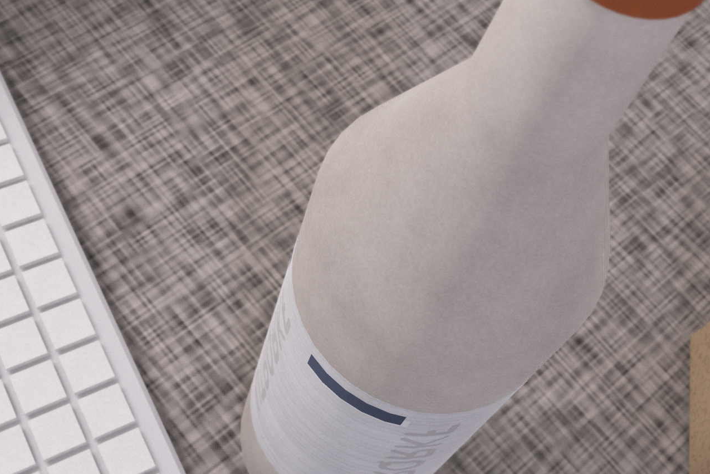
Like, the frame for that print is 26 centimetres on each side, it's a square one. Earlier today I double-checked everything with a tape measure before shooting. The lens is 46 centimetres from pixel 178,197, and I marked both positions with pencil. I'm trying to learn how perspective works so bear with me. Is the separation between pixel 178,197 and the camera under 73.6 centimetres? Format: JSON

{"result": true}

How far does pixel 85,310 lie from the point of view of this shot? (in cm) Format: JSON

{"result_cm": 41.4}

